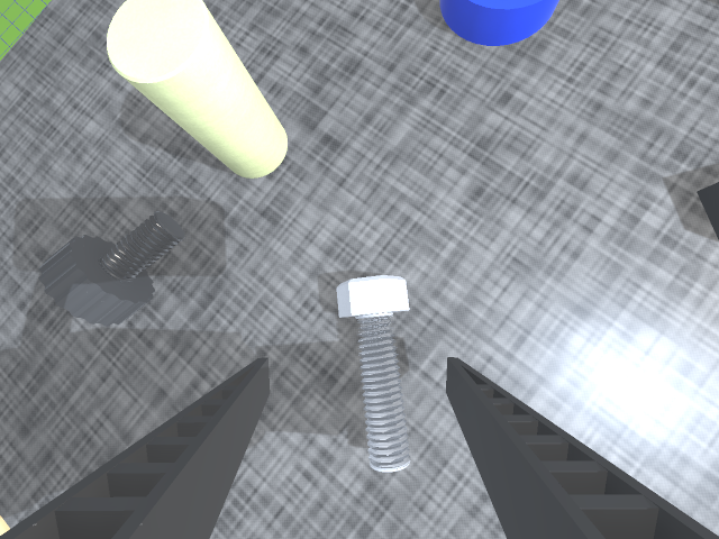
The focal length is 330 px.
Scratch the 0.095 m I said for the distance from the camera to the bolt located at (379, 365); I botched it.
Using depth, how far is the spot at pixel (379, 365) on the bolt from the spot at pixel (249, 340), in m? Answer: It comes to 0.064 m.
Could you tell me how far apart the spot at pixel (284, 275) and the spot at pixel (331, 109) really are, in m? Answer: About 0.086 m.
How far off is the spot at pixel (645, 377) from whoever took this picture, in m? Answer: Roughly 0.128 m from the viewpoint.
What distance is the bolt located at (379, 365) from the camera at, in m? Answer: 0.125 m, roughly.
